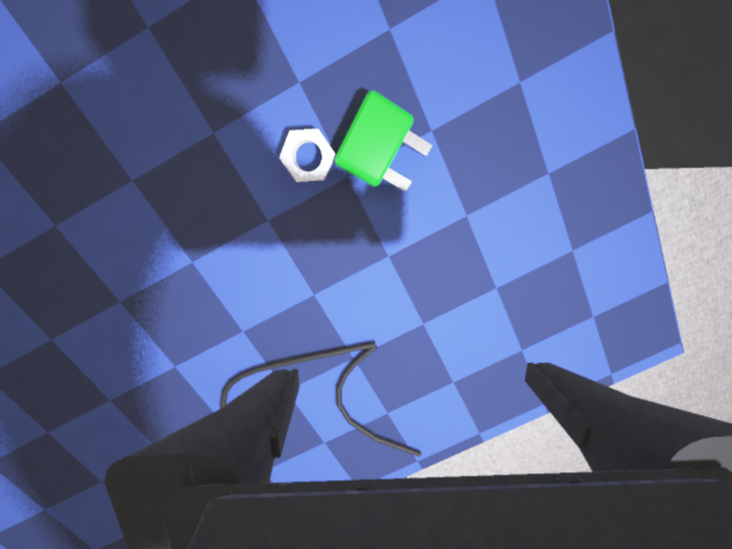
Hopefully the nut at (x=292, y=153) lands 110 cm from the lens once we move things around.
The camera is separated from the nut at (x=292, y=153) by 16.9 cm.
